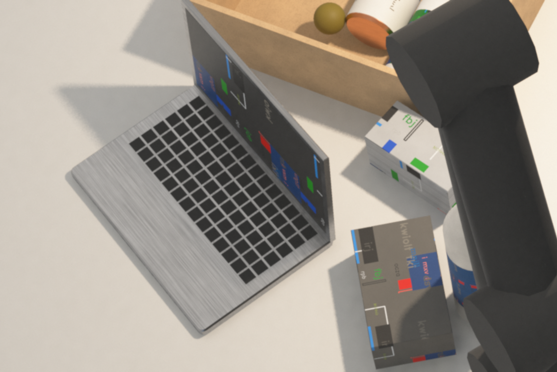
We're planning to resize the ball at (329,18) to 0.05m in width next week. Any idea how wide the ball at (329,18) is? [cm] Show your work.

Distance from the camera ~ 322.4 cm
Edge pixels: (318, 29), (340, 7)
Size in the image = sqrt((340 - 318)**2 + (29 - 7)**2) = 31 px
Focal length ~ 2510 px
Real size = distance from the camera * size in the image / focal length = 322.4 * 31 / 2510 = 4.0 cm
